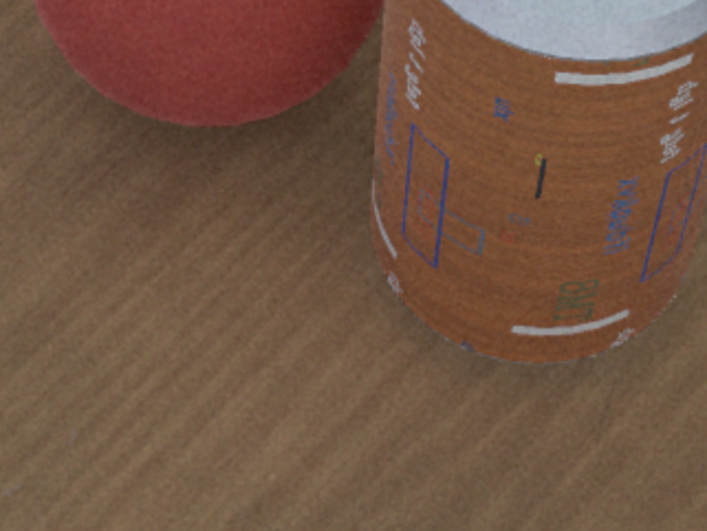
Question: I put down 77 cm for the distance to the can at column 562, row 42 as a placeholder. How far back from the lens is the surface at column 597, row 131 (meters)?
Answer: 0.489 m

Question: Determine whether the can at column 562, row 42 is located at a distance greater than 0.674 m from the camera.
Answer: no

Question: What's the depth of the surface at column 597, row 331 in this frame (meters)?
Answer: 0.56 m

